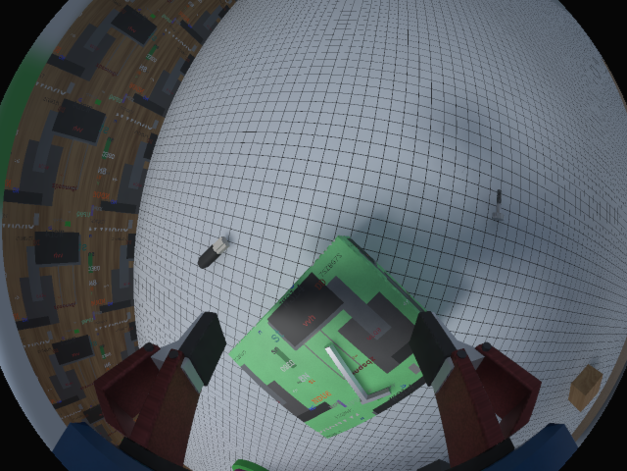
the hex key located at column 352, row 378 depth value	107mm
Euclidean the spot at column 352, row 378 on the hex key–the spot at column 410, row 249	108mm
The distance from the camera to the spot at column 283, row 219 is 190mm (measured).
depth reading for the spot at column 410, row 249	161mm
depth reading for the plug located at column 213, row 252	197mm
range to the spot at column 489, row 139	138mm
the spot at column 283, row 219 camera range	190mm
